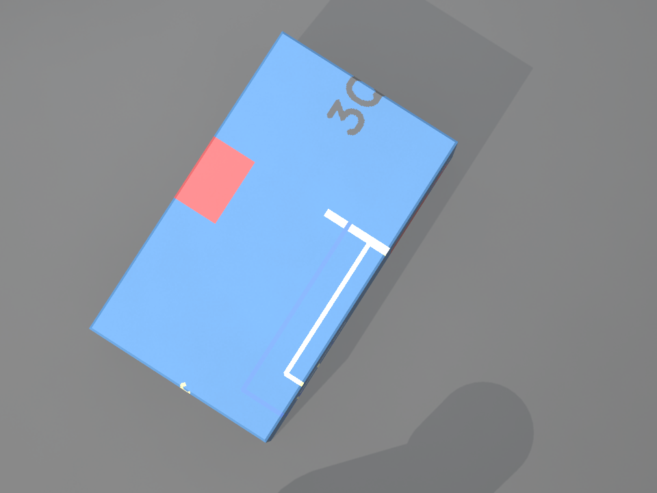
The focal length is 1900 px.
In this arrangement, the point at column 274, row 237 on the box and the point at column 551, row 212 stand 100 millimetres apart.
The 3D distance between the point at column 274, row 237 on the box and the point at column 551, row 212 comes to 100 millimetres.
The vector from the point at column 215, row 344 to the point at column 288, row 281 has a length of 30 millimetres.
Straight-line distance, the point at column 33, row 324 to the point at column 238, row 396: 85 millimetres.
